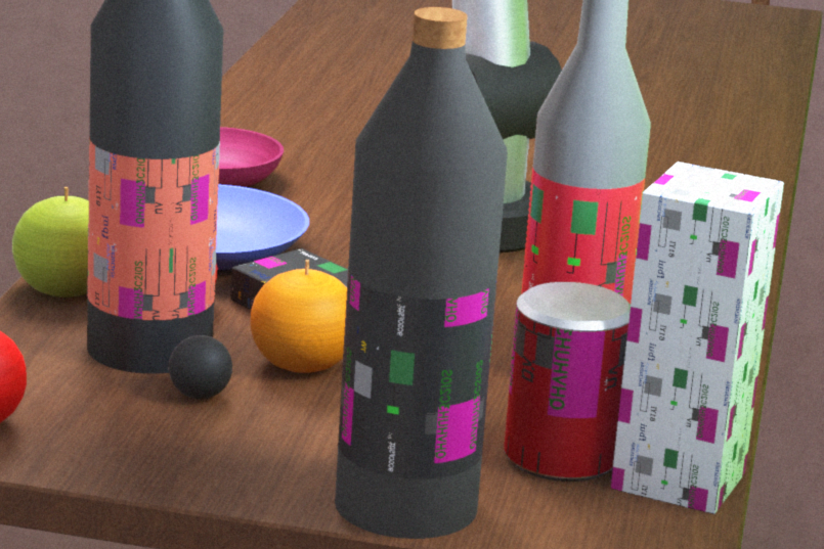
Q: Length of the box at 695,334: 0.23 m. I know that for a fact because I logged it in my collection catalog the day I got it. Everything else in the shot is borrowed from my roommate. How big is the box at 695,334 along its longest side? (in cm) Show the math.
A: Actual size = 23.0 cm (given)
Answer: 23.0 cm
